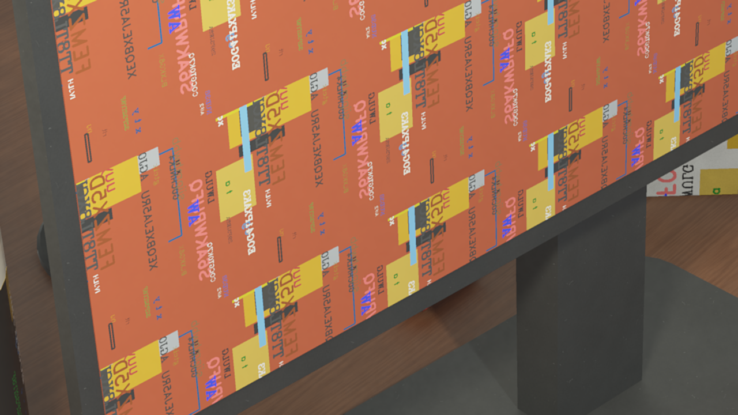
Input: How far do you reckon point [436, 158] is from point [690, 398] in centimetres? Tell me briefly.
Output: Roughly 22.6 cm.
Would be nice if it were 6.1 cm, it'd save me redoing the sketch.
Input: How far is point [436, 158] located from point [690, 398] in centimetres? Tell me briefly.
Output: I'd say 22.6 cm.
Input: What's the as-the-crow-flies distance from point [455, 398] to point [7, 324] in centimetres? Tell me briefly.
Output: 24.2 cm
